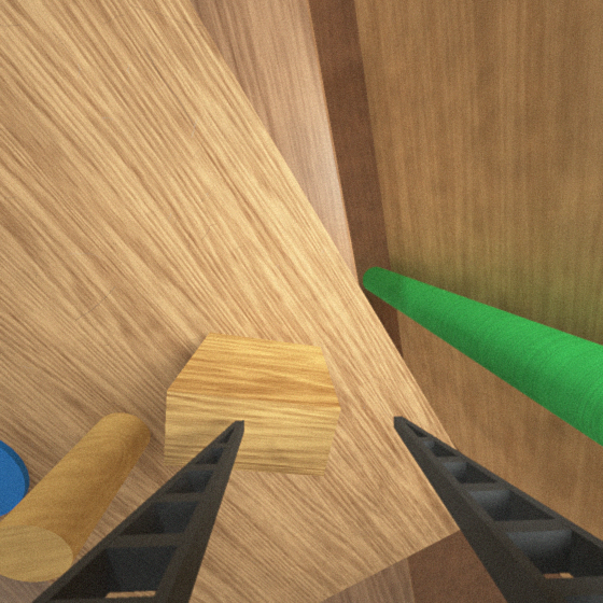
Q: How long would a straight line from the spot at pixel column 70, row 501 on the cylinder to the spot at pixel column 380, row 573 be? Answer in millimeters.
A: 325 mm
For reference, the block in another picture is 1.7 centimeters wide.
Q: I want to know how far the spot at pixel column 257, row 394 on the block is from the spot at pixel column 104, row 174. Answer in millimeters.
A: 163 mm
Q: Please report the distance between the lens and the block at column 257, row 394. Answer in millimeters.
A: 124 mm
